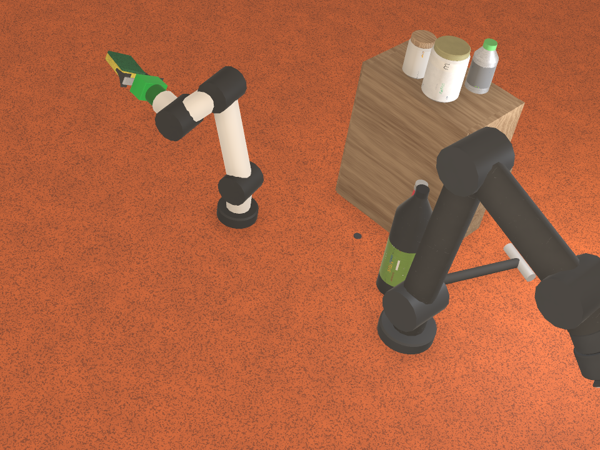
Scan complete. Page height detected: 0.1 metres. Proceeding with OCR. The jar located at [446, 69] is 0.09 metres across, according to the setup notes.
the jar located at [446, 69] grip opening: 0.09 metres
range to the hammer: 2.47 metres
